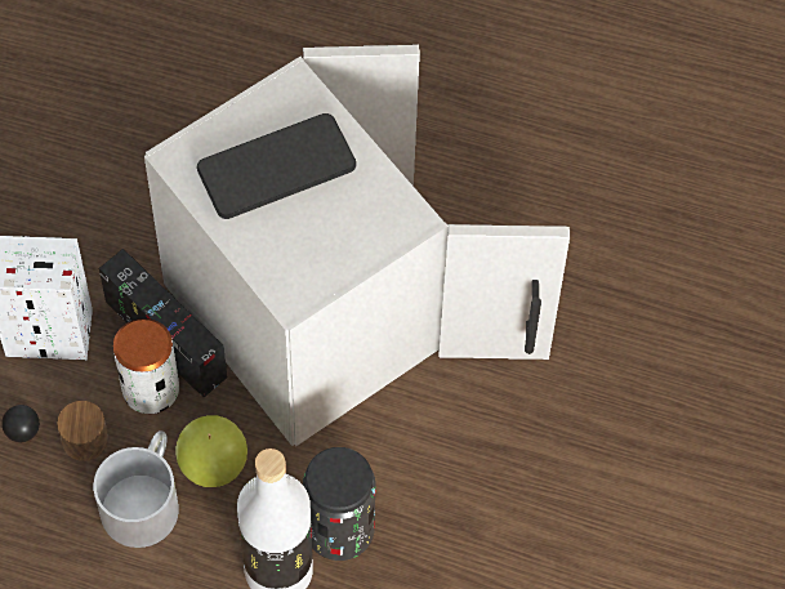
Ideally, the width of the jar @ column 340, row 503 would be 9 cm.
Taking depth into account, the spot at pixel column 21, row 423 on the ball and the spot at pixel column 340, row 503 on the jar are 40 cm apart.
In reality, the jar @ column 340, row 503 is 7 cm wide.
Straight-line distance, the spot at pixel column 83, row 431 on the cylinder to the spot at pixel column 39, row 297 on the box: 16 cm.
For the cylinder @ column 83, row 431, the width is 5 cm.
